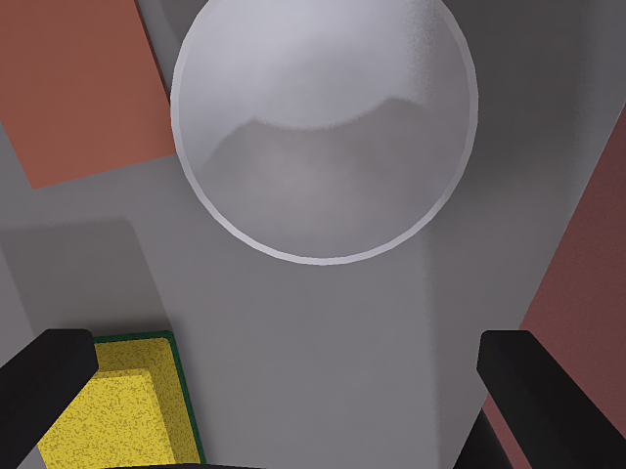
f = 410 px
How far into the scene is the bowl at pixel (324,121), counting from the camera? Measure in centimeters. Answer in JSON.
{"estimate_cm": 17.6}
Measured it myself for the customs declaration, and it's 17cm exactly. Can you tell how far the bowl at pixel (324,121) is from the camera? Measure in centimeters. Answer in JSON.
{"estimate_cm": 17}
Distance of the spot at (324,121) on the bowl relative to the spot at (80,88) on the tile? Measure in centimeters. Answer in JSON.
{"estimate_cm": 10.1}
